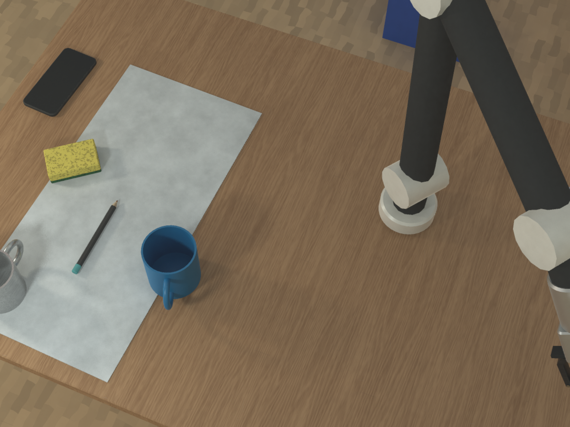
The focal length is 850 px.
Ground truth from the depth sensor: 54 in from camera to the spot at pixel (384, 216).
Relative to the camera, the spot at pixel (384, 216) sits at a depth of 54 in.
